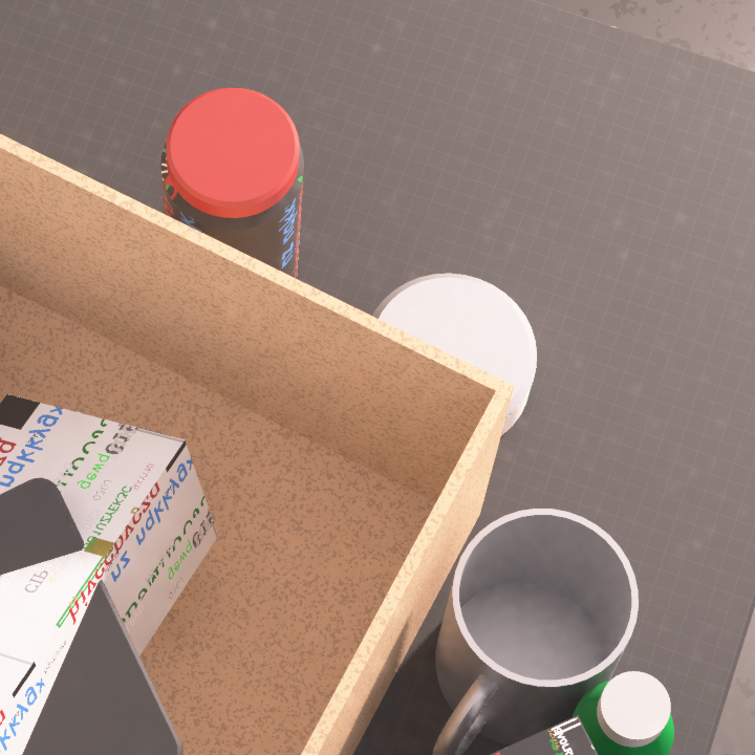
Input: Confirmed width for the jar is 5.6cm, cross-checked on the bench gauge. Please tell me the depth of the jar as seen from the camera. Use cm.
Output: 108.8cm
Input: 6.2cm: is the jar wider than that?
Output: No
